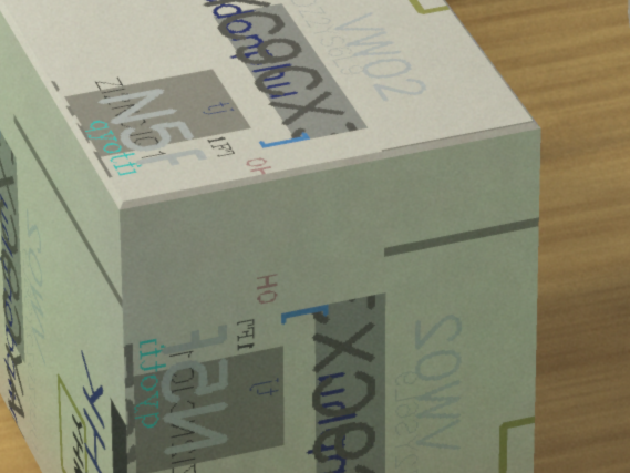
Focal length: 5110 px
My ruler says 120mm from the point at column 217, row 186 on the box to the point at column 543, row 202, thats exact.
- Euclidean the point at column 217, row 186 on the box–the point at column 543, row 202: 120mm
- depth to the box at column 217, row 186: 578mm
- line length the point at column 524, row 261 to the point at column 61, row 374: 60mm
